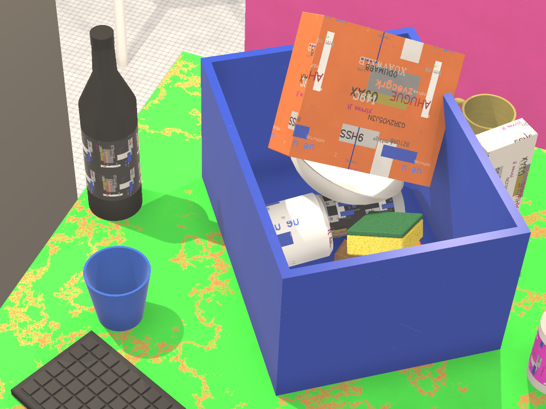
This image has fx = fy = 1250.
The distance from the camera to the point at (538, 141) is 2.26 m.
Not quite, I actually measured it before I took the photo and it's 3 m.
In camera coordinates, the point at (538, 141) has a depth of 3 m.
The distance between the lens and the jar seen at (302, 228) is 2.11 m.
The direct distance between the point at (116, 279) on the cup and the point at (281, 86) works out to 0.46 m.
